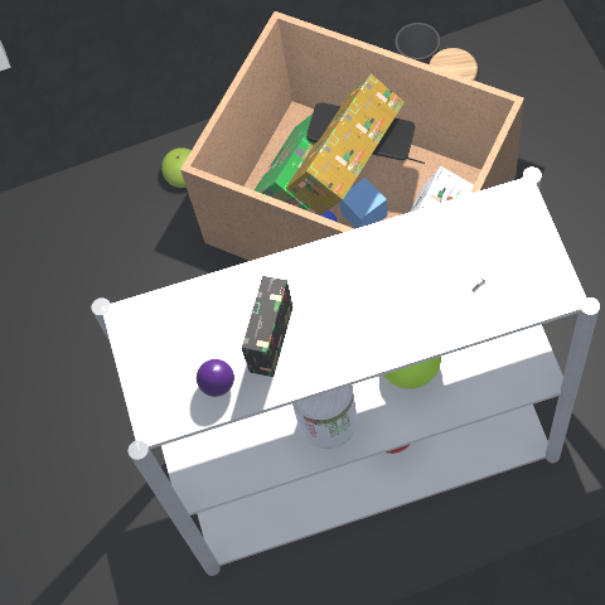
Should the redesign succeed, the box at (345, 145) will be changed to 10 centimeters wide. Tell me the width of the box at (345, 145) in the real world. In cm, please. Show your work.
Depth ≈ 185.2 cm
Edge pixels: (325, 130), (367, 158)
Apparent span = √((367 − 325)² + (158 − 130)²) = 50 px
Focal length ≈ 1300 px
Actual span = depth × apparent span / focal length = 185.2 × 50 / 1300 = 7.1 cm
